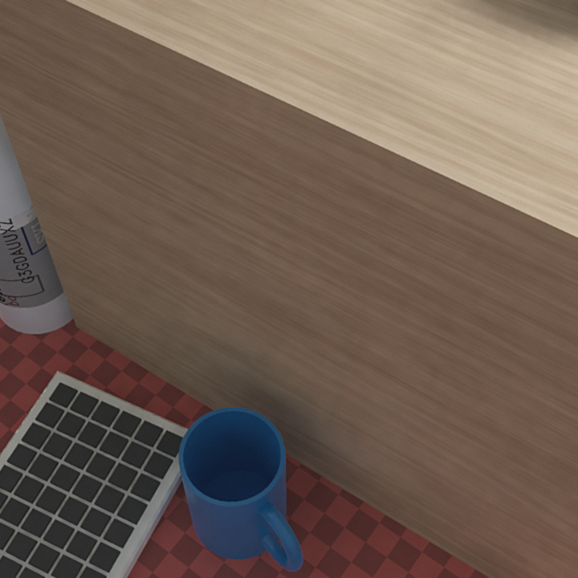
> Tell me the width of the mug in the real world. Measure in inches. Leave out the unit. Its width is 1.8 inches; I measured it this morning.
1.8
